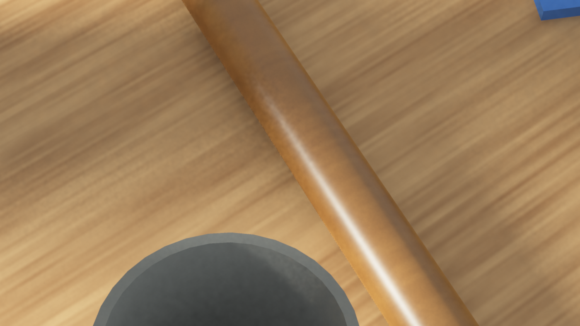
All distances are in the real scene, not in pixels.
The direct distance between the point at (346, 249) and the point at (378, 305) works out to 2.3 cm.
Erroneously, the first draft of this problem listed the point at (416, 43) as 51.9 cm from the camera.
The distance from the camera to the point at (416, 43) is 53.5 cm.
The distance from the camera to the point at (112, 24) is 53.9 cm.
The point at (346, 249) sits 46.4 cm from the camera.
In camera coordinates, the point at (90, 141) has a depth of 50.7 cm.
